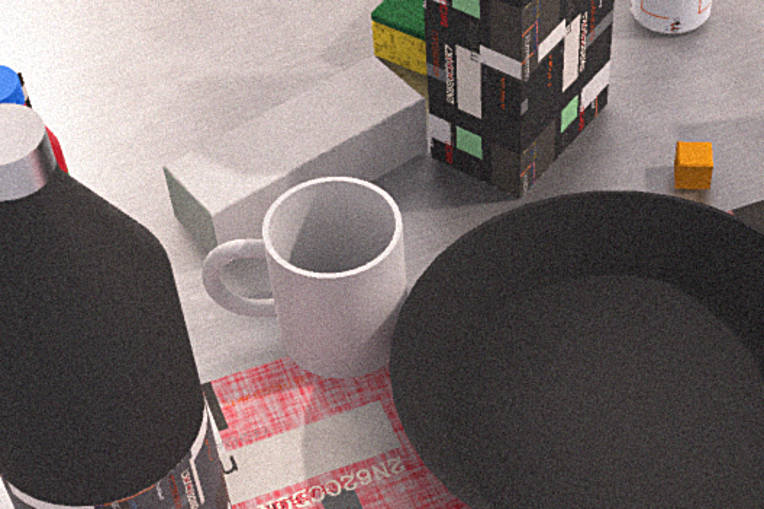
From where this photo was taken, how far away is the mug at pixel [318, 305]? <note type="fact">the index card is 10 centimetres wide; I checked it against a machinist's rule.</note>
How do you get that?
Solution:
Physical size ≈ 8.8 cm
Opposite edges: (264, 219), (396, 320)
Apparent size = √((396 - 264)² + (320 - 219)²) = 166 px
Focal length ≈ 1530 px
Depth = focal length · physical size / apparent size = 1530 · 8.8 / 166 = 81.1 cm
